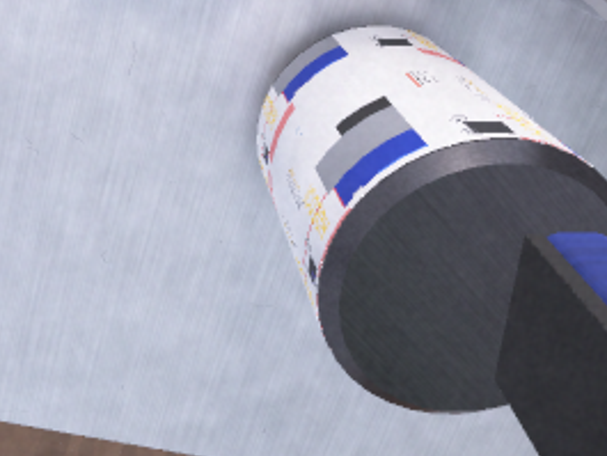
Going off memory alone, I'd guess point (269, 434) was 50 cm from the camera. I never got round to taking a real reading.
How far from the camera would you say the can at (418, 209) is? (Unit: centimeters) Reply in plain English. Around 19.6 cm.
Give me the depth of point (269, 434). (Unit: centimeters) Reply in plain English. 36 cm, roughly.
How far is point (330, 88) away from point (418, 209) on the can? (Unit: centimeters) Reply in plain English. Roughly 6.6 cm in a straight line.
